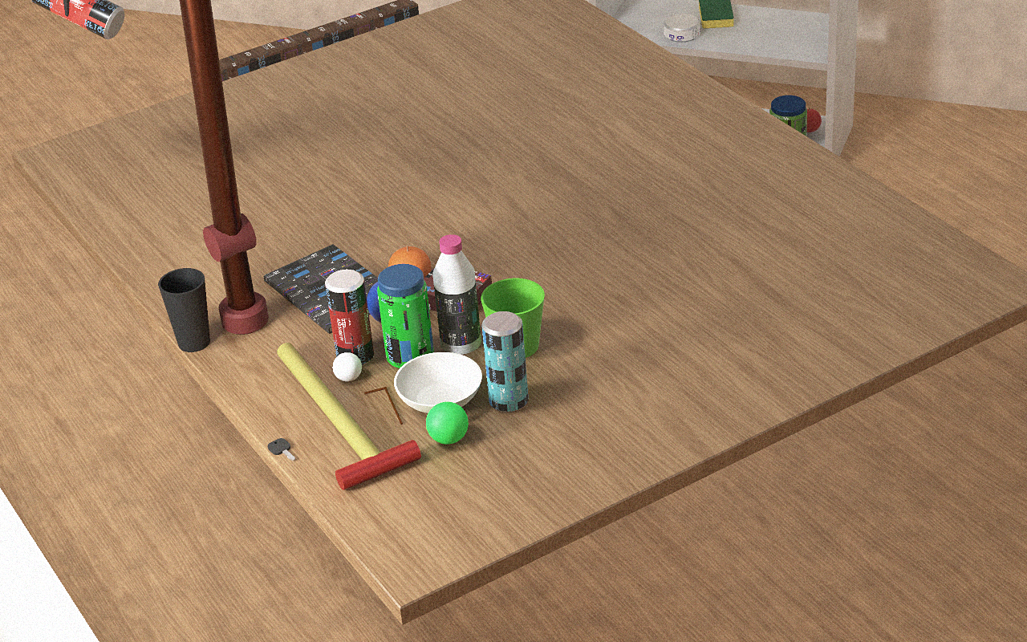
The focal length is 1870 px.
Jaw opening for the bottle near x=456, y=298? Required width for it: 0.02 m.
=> Approximately 0.06 m.
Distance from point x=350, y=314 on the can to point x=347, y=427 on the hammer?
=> Approximately 0.17 m.
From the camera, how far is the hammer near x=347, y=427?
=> Approximately 2.46 m.
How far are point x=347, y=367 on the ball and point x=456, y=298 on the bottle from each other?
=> Approximately 0.18 m.
